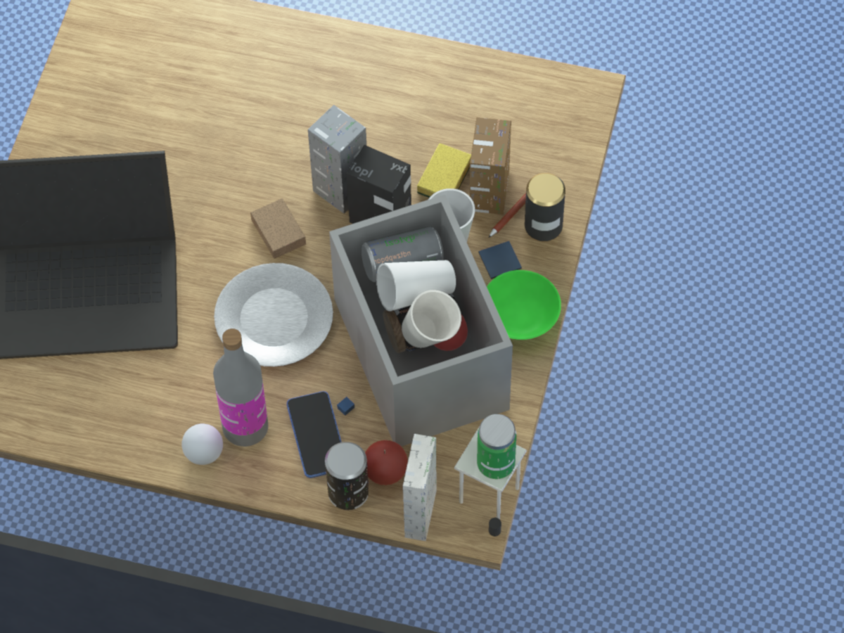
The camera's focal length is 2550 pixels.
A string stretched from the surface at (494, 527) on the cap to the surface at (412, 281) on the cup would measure 0.41m.
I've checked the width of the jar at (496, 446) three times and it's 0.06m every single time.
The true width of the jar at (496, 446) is 0.06m.
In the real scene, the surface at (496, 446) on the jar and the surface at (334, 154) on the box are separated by 0.65m, point to point.
